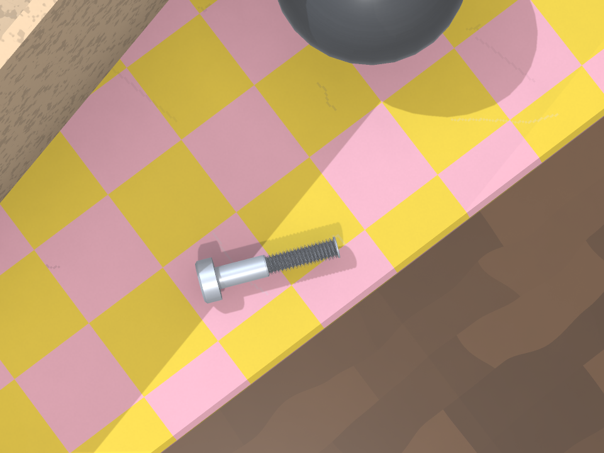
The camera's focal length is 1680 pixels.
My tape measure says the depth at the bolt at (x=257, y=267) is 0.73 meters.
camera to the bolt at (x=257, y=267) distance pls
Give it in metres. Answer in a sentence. The bolt at (x=257, y=267) is at a depth of 0.73 meters.
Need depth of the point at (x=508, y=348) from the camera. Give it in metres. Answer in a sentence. The camera is separated from the point at (x=508, y=348) by 1.544 meters.
